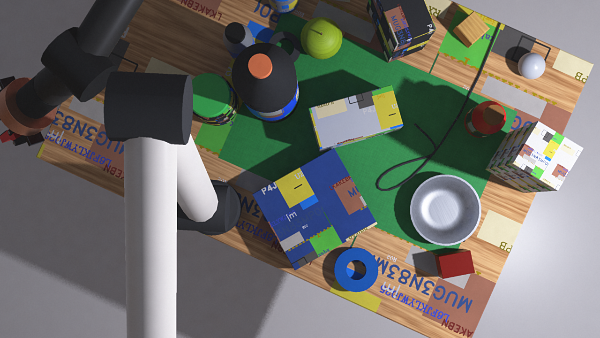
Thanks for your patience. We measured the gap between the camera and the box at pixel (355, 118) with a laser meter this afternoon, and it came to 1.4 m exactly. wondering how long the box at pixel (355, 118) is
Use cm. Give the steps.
Depth = 140.0 cm (from the question)
Opposite edges: (313, 130), (397, 106)
Span in pixels = sqrt((397 - 313)**2 + (130 - 106)**2) = 87 px
Focal length ~ 880 px
Actual span = depth * span in pixels / focal length = 140.0 * 87 / 880 = 13.8 cm
